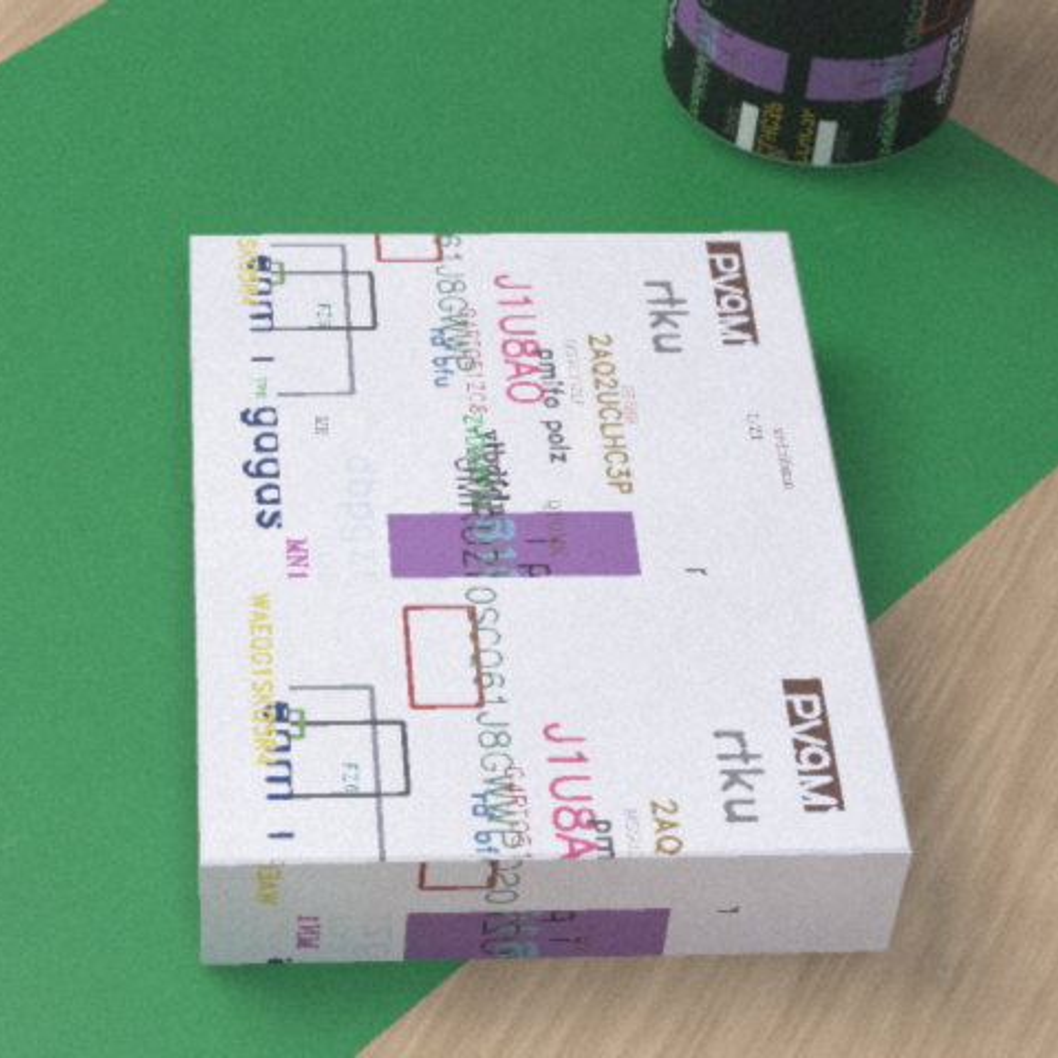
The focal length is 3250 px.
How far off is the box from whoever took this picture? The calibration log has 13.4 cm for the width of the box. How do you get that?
Actual size ≈ 13.4 cm (from the question)
Endpoints: (195, 600), (858, 589)
Size in the image = √((858 - 195)² + (600 - 589)²) = 663 px
Distance from the camera = focal length × actual size / size in the image = 3250 × 13.4 / 663 = 65.7 cm
